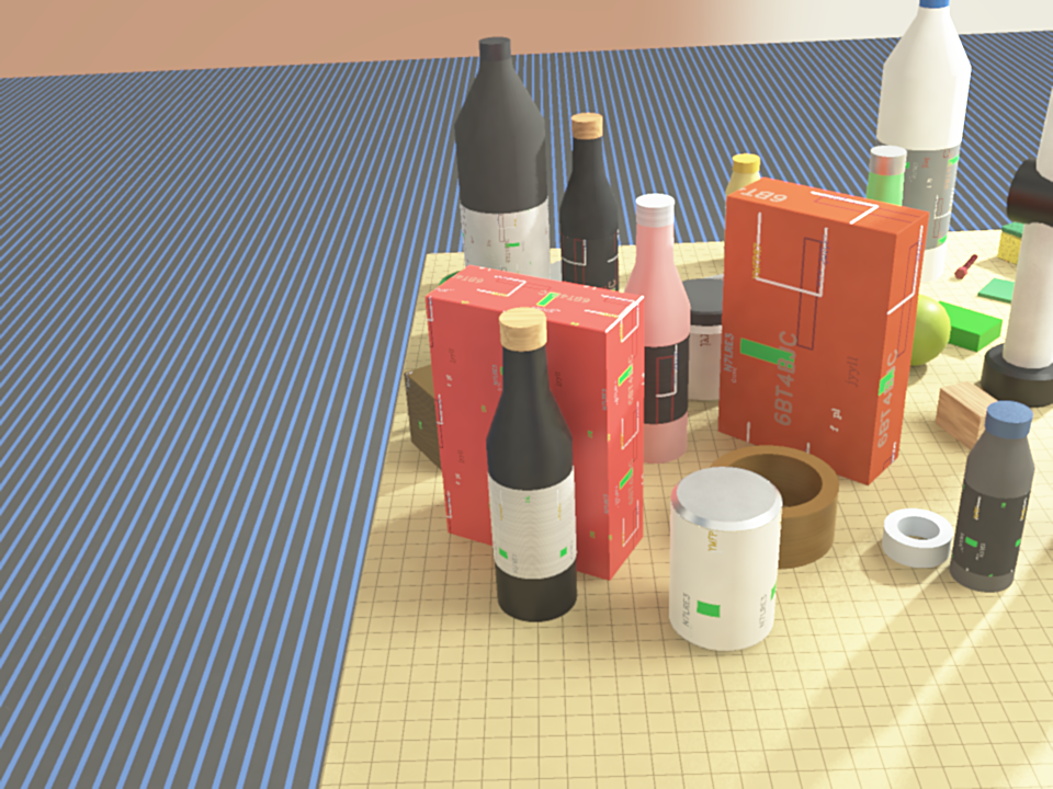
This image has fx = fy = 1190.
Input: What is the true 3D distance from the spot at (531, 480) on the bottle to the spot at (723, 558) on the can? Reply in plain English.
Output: About 13.7 centimetres apart.
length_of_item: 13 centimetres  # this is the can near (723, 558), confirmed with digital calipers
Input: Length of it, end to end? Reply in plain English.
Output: 13 centimetres.
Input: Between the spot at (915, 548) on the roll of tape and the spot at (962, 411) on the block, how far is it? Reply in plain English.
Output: I get 20.3 centimetres.
